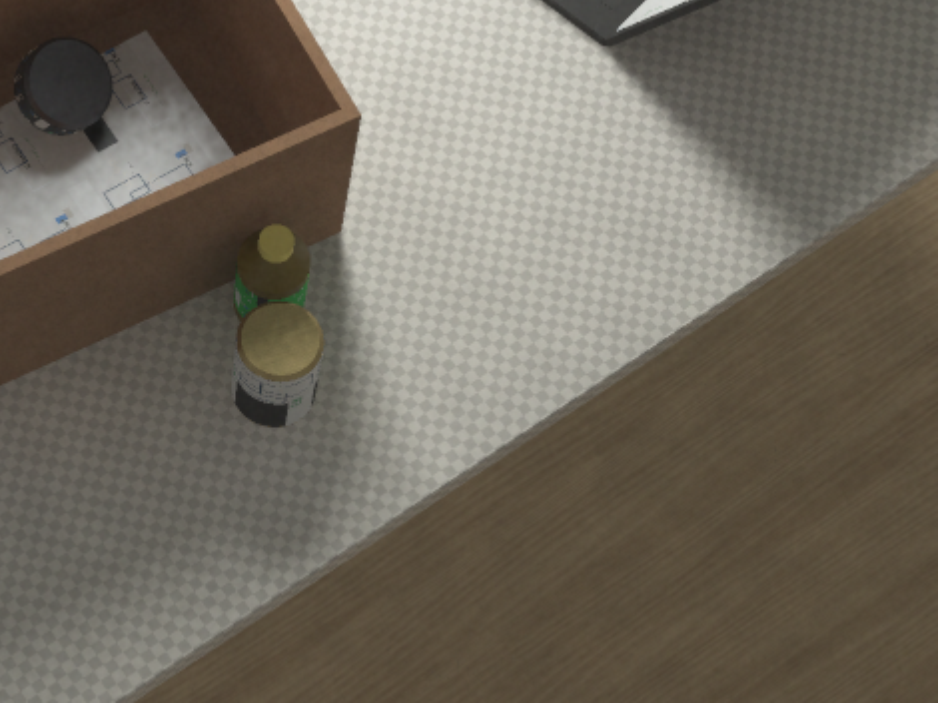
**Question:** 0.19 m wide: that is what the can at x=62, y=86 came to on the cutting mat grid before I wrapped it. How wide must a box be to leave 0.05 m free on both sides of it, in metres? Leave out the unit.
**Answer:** 0.29

